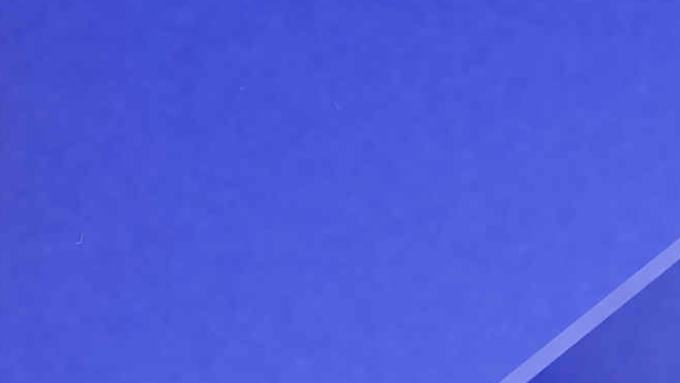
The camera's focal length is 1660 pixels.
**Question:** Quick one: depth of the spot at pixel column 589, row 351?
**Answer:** The depth of the spot at pixel column 589, row 351 is 24.8 inches.

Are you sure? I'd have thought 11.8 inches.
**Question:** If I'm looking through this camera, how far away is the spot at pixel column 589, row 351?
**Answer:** Measured from the camera, the spot at pixel column 589, row 351 is 24.8 inches away.

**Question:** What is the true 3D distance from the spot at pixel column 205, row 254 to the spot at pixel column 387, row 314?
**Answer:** The straight-line distance between the spot at pixel column 205, row 254 and the spot at pixel column 387, row 314 is 1.6 inches.

